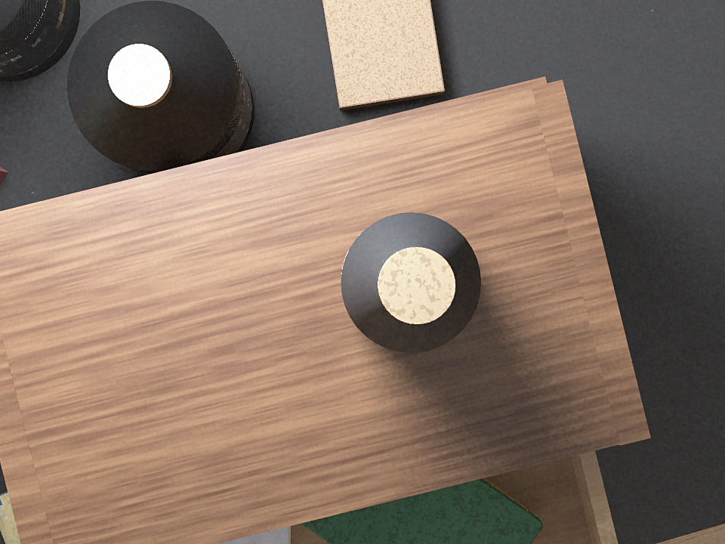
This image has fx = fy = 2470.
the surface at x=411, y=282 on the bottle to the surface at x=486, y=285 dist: 23.5 cm
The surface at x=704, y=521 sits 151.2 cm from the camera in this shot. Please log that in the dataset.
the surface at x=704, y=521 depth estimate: 151.2 cm
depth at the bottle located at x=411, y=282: 96.1 cm
